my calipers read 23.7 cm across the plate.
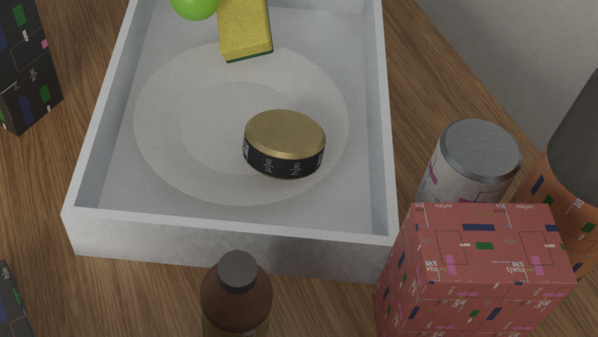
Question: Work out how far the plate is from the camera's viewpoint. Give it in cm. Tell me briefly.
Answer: The z-distance from the camera to the plate is 72.1 cm.

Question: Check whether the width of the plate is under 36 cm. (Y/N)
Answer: Y

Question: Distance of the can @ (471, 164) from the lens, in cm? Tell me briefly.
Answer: The can @ (471, 164) is at a depth of 55.6 cm.

